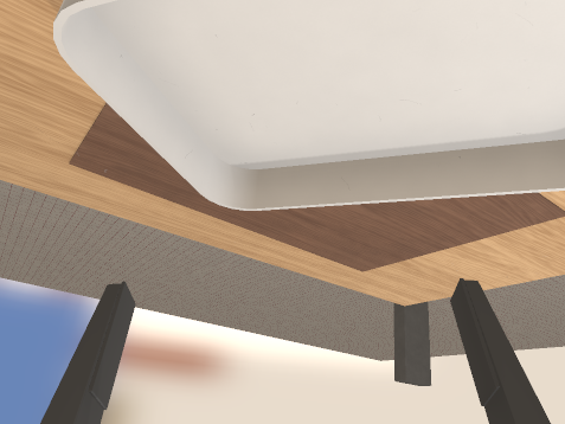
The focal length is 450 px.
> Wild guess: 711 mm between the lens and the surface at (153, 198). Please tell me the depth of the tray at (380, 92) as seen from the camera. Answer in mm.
The depth is 252 mm.
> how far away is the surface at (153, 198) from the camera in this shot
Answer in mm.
Close to 418 mm.
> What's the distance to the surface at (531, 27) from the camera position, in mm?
It's about 203 mm away.
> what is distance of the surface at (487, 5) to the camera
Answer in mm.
195 mm or so.
